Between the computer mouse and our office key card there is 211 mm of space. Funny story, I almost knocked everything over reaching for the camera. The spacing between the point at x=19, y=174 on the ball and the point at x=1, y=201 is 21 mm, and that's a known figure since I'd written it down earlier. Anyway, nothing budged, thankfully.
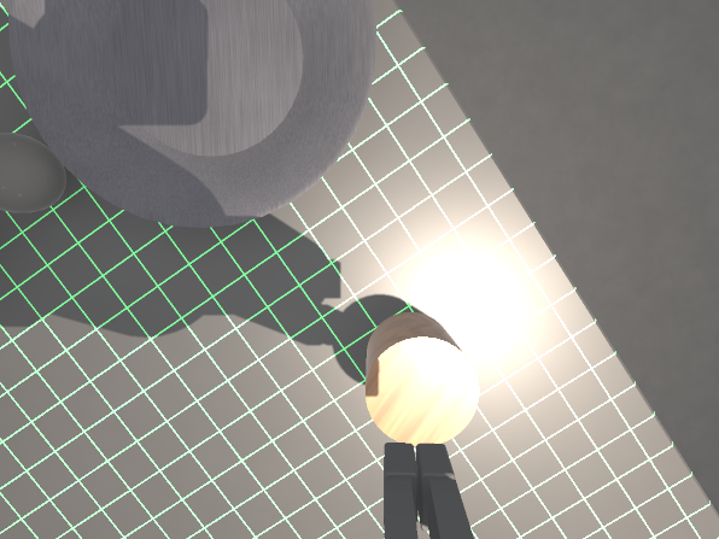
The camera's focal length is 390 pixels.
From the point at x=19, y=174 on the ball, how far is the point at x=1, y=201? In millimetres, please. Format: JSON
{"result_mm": 21}

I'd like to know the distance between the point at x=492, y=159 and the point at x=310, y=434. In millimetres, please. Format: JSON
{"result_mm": 233}

